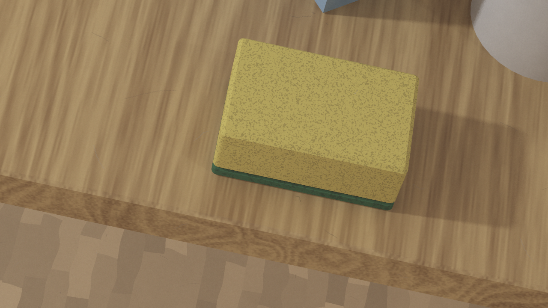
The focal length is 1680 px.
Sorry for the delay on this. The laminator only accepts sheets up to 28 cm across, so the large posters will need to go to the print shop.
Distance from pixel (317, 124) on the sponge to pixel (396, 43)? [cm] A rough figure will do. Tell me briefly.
That's roughly 10 cm.
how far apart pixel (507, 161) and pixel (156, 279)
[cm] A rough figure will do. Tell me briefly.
Straight line: 66 cm.
